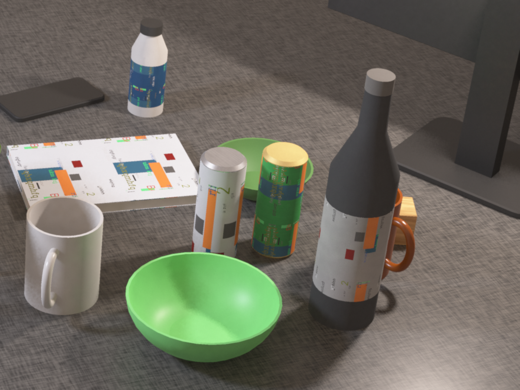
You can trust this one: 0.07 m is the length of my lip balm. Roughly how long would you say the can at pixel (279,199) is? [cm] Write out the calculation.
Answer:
Distance from the camera: about 172.4 cm
Endpoints: (270, 258), (287, 142)
Apparent size = sqrt((287 - 270)^2 + (258 - 142)^2) = 117 px
Focal length: about 1470 px
Real size = distance from the camera * apparent size / focal length = 172.4 * 117 / 1470 = 13.7 cm
